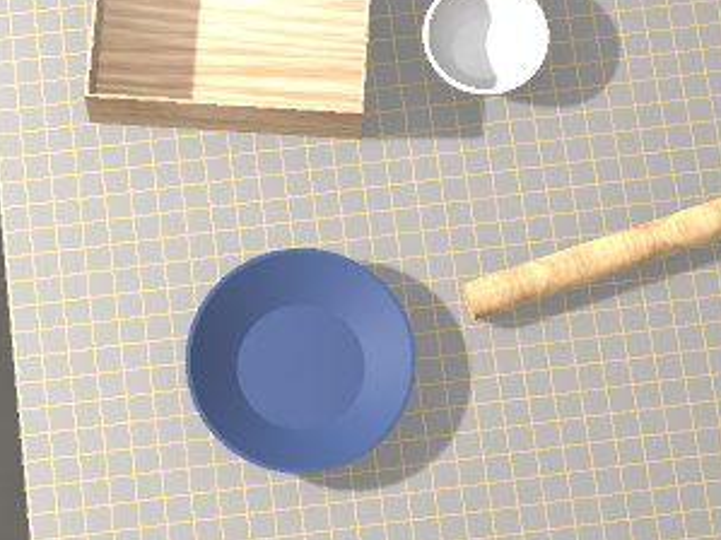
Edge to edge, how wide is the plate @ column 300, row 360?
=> ~0.14 m.
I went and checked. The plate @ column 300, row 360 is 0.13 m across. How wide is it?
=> 0.13 m.
